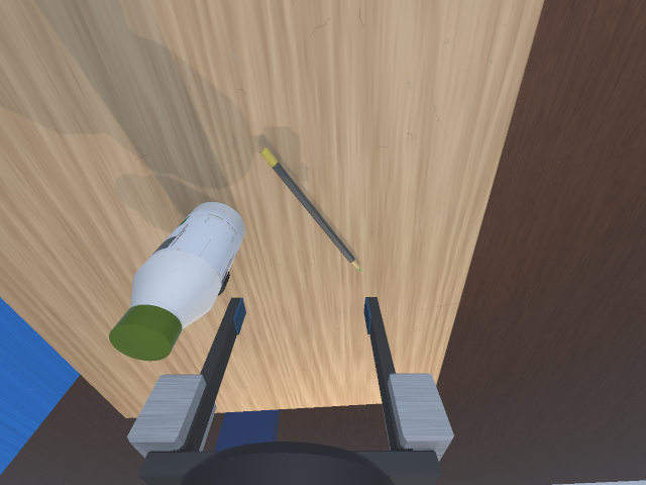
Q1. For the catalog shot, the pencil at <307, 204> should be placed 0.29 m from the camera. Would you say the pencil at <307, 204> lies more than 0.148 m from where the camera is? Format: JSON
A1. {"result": true}

